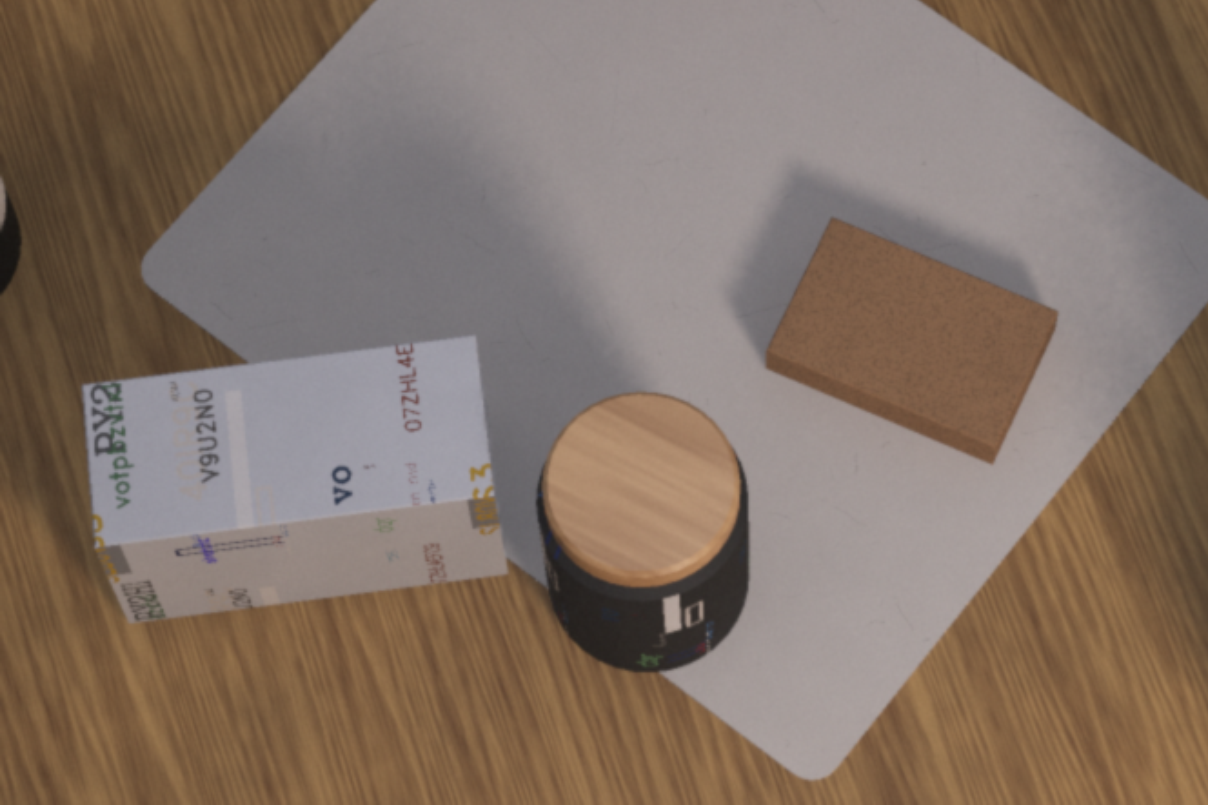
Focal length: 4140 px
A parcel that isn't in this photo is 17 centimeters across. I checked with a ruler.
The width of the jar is 8 centimeters.
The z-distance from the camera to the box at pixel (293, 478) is 159 centimeters.
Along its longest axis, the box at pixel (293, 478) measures 15 centimeters.
